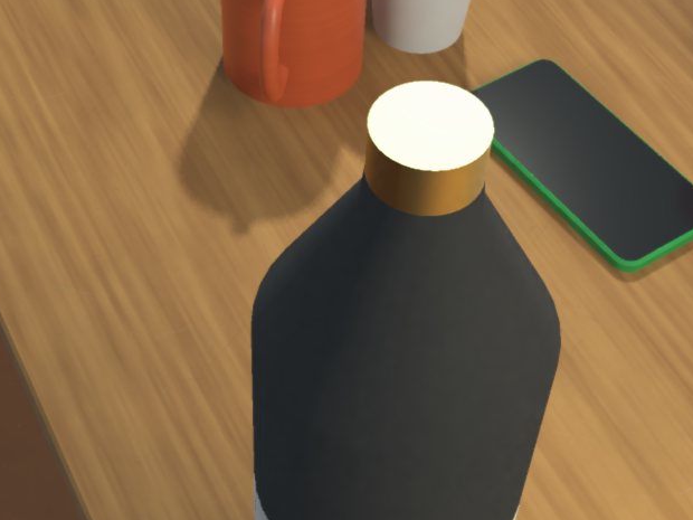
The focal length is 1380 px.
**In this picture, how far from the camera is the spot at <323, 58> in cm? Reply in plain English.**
The spot at <323, 58> is at a depth of 75.9 cm.

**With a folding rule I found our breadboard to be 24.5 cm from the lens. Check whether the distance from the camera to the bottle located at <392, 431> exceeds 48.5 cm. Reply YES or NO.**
NO

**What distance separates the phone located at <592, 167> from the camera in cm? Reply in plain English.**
The phone located at <592, 167> has a depth from the camera of 74.9 cm.

